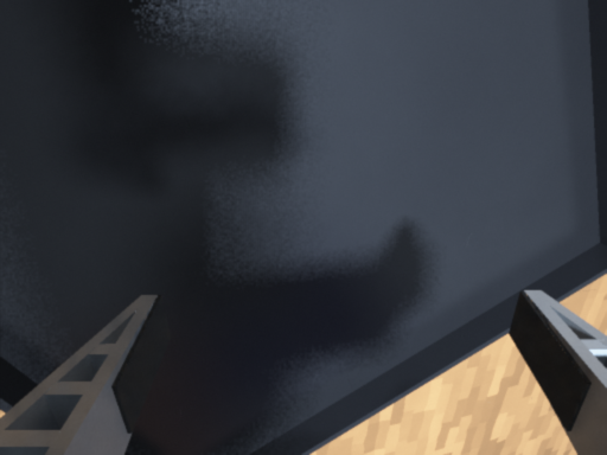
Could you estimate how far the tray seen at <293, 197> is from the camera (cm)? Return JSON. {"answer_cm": 18}
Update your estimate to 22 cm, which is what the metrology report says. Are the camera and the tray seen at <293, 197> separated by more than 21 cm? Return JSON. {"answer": true}
